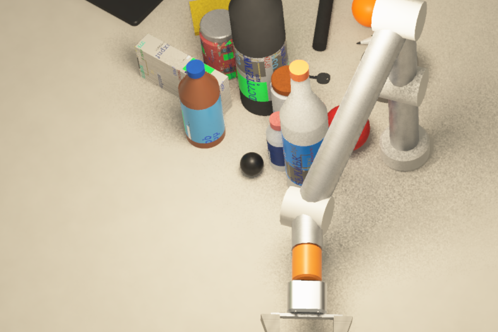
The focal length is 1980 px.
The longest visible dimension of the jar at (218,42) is 0.11 meters.
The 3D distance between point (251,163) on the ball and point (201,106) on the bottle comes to 0.13 meters.
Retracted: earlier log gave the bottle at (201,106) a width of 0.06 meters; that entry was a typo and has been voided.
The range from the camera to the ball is 3.26 meters.
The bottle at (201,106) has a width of 0.07 meters.
